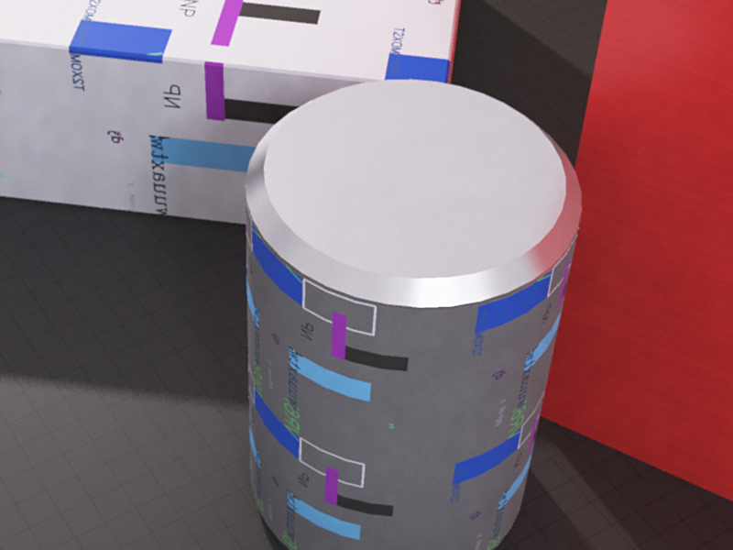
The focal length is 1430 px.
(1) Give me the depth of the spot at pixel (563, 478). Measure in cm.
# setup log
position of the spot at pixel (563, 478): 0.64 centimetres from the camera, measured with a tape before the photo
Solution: It looks closer to 39 centimetres, so I'd double-check that 0.64 centimetres.
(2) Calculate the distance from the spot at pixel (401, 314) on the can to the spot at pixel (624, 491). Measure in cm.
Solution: 13 centimetres.
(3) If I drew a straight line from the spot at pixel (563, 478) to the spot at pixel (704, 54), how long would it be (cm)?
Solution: 13 centimetres.
